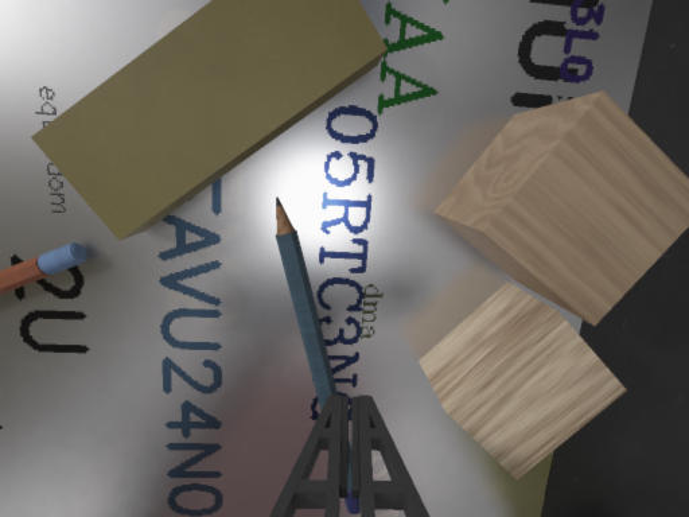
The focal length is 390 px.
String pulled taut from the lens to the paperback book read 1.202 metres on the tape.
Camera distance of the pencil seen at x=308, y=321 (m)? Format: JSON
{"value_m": 0.155}

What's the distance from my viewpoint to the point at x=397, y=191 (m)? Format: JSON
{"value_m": 0.154}

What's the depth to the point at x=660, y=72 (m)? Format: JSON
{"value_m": 0.152}

